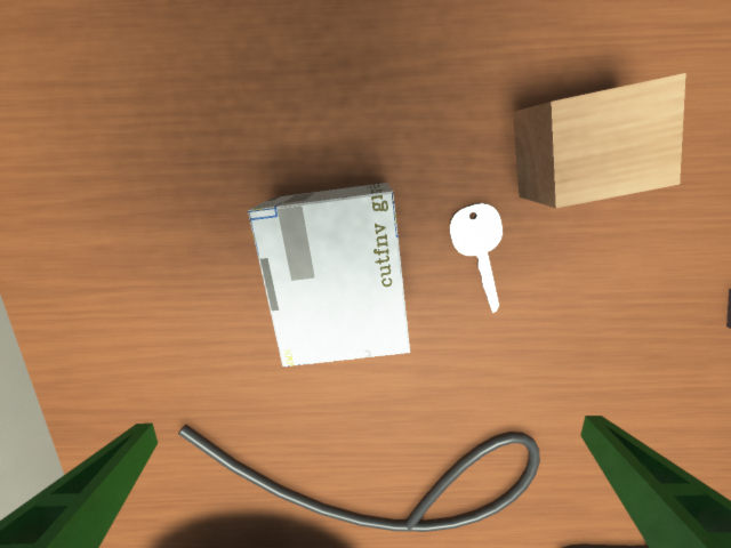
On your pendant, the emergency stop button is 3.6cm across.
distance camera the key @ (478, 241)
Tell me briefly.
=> The distance between the lens and the key @ (478, 241) is 18.8cm.
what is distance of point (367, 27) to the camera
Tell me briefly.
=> The z-distance from the camera to point (367, 27) is 16.3cm.
